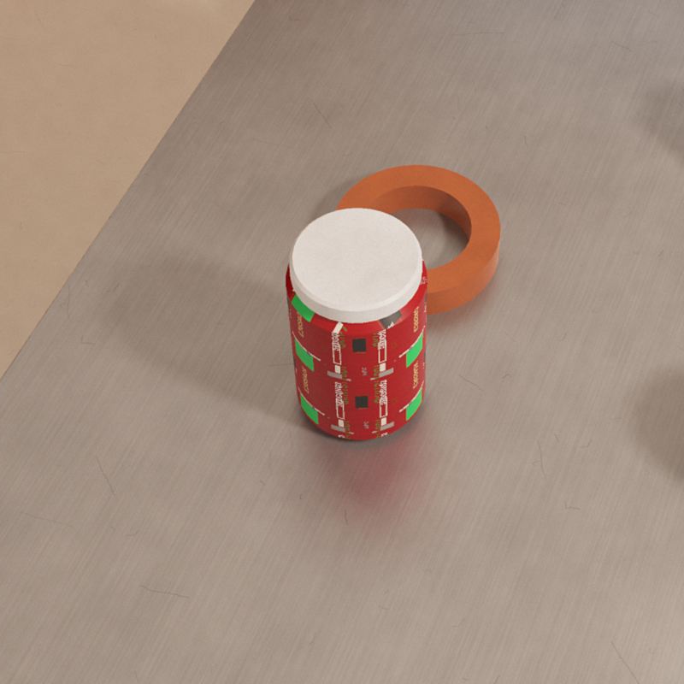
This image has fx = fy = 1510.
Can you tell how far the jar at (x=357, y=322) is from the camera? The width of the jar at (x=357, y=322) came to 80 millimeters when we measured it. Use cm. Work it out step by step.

Actual size = 8.0 cm (from the question)
Opposite edges: (290, 324), (426, 324)
Apparent size = 426 - 290 = 136 px
Distance = focal length * actual size / apparent size = 1510 * 8.0 / 136 = 88.8 cm
